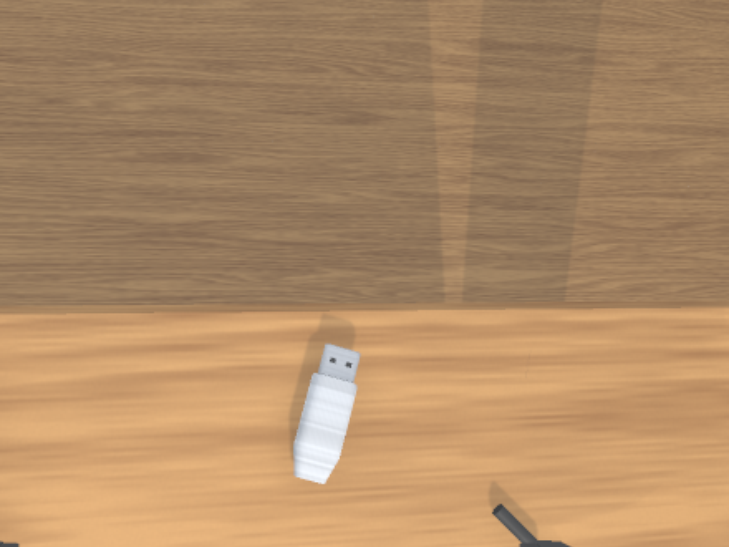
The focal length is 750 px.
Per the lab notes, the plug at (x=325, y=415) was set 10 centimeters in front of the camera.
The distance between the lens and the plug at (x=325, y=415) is 10 centimeters.
